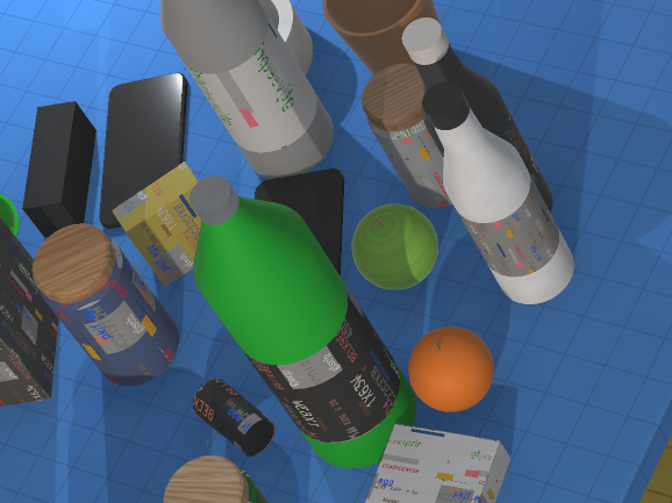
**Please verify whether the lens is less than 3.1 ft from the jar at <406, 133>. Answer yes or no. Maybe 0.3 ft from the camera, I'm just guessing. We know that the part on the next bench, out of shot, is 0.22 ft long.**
No.

